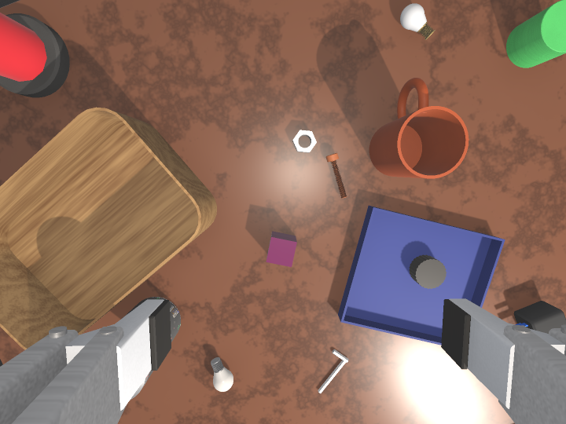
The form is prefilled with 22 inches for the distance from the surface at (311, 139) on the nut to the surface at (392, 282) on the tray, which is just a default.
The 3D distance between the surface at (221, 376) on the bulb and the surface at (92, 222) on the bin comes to 10.3 inches.
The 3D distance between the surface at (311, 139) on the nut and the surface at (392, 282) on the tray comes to 8.5 inches.
